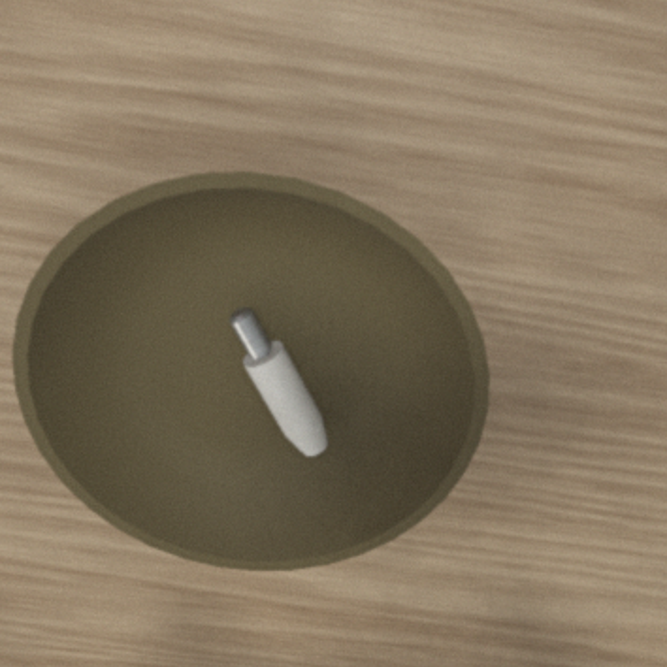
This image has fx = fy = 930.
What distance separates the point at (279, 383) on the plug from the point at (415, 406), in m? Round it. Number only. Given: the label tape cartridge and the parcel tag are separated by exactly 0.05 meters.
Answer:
0.03
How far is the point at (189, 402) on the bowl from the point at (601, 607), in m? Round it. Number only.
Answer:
0.13
